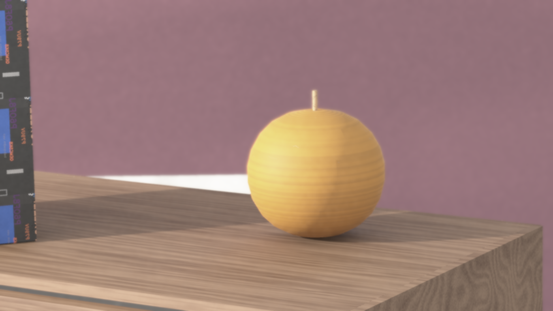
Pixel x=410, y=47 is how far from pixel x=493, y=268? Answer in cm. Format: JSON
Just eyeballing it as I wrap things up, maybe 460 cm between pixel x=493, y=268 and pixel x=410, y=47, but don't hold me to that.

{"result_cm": 390}

